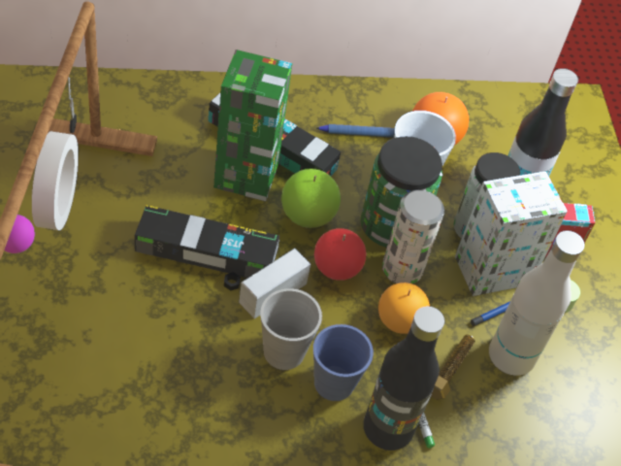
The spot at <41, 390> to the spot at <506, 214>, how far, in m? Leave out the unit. 0.57
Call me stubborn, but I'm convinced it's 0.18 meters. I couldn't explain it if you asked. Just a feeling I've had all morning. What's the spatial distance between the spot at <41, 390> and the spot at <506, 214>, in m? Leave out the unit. 0.57
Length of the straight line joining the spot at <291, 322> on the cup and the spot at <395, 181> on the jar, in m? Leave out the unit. 0.21
